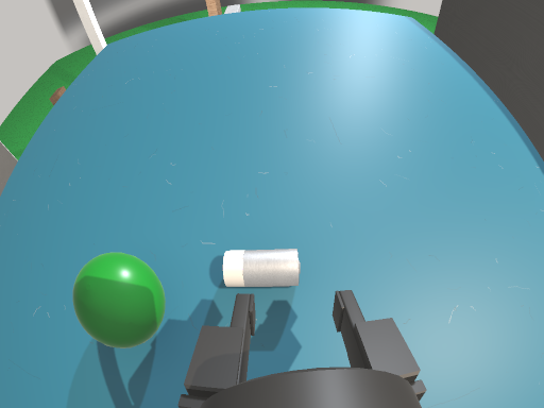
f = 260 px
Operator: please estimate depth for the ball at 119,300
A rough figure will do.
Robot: ~12 cm
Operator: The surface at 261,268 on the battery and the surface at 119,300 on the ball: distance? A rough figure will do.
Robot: ~9 cm
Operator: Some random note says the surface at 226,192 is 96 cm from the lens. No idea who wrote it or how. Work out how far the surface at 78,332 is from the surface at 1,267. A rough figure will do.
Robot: ~19 cm
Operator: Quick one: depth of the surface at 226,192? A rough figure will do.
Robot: ~23 cm
